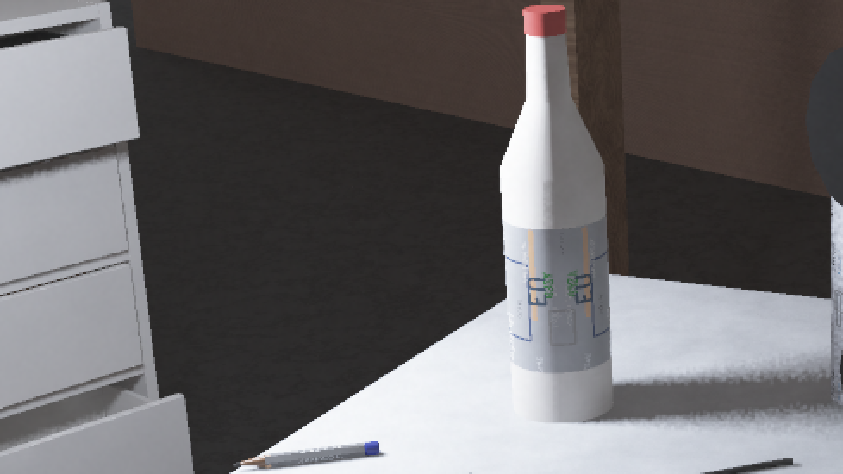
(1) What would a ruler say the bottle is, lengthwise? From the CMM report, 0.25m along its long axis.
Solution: 0.25m.
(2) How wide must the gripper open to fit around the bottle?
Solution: 0.06m.
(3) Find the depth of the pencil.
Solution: 1.19m.
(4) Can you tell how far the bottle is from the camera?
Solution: 1.2m.
